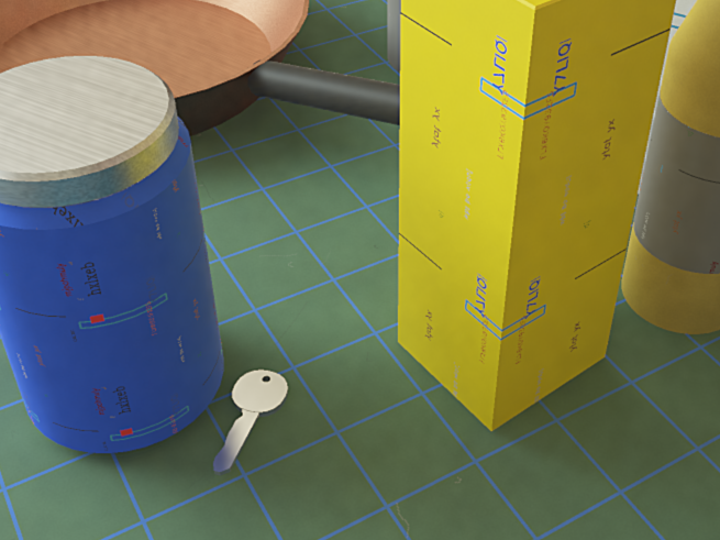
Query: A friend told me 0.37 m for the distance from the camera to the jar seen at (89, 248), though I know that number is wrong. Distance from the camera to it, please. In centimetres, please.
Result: ~35.4 centimeters
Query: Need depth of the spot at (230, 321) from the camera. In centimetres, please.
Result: ~49.2 centimeters
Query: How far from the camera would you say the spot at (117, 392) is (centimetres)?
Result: ~40.4 centimeters
